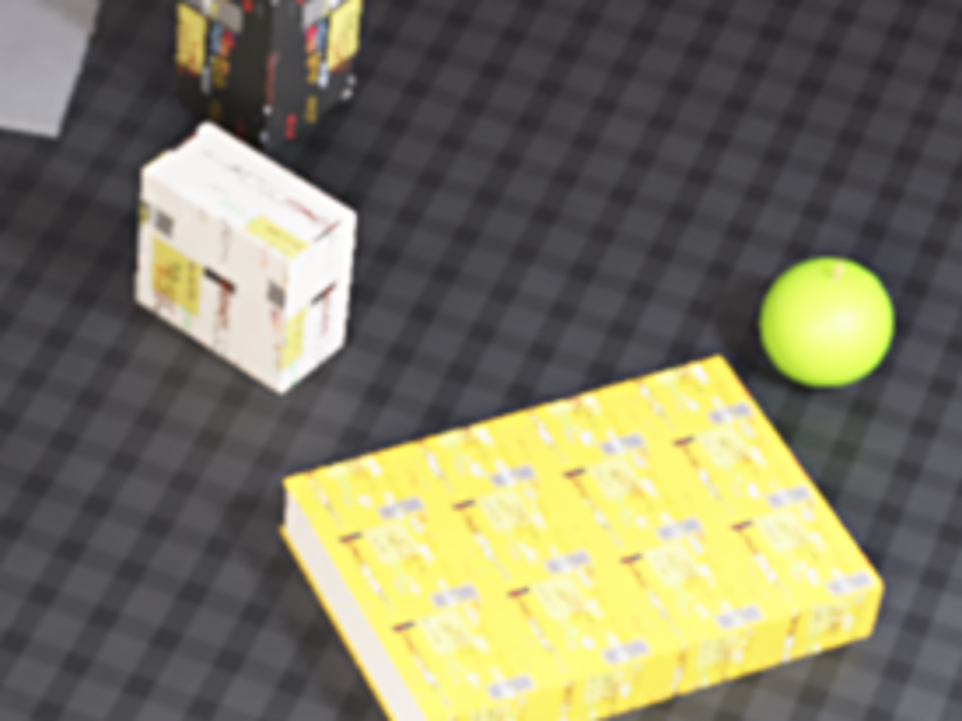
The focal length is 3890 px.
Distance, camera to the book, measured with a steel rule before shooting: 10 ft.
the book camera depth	10 ft
